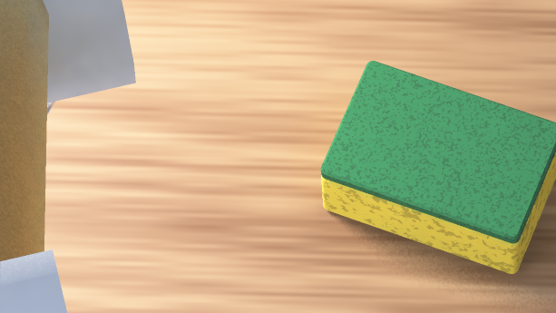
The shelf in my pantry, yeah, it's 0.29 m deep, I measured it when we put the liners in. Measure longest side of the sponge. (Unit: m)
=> 0.09
